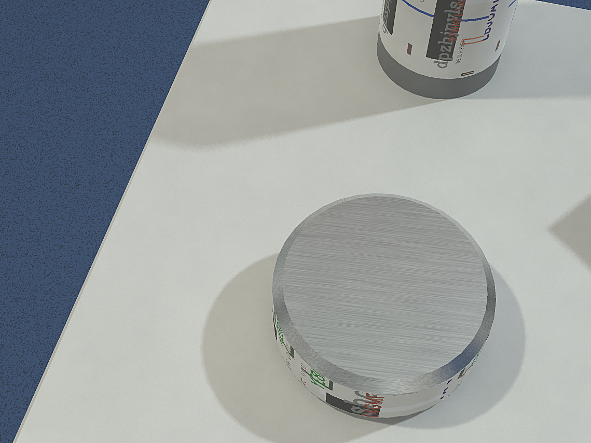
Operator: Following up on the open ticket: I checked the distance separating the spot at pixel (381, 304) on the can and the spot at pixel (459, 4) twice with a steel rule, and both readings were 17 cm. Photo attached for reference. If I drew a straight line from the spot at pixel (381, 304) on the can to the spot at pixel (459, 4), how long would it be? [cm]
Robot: It comes to 17 cm.
